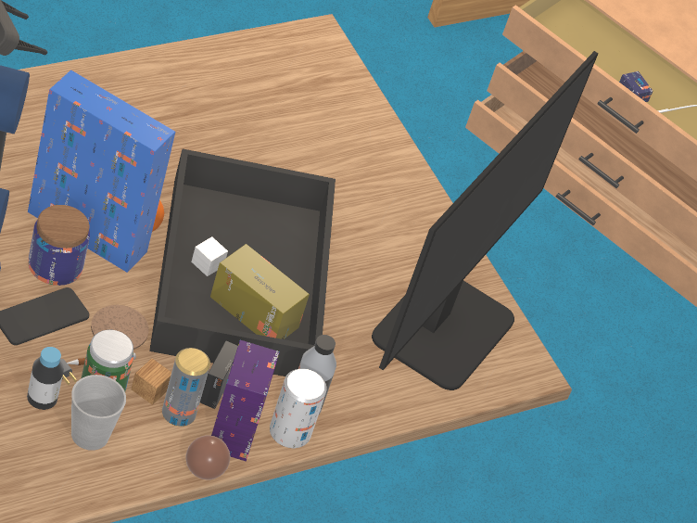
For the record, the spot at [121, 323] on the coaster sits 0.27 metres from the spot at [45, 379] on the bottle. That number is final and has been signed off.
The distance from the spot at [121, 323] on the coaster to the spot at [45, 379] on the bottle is 0.27 metres.
